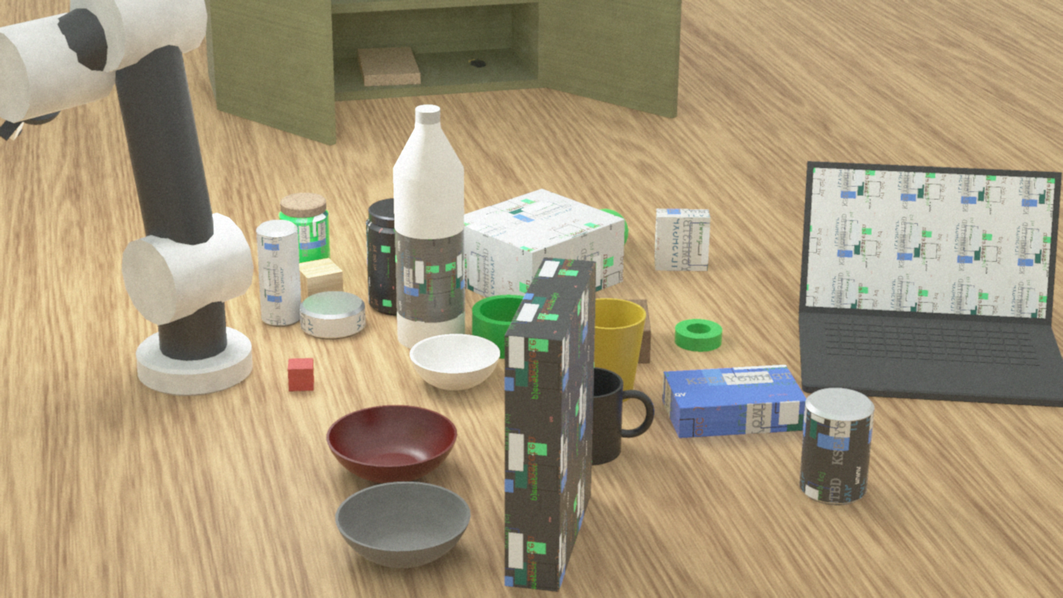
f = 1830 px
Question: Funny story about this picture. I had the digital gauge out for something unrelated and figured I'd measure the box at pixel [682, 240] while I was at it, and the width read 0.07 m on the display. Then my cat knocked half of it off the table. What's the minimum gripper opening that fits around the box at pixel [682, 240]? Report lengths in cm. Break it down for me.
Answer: Real span ≈ 7.0 cm (as stated)
So the width is 7.0 cm.
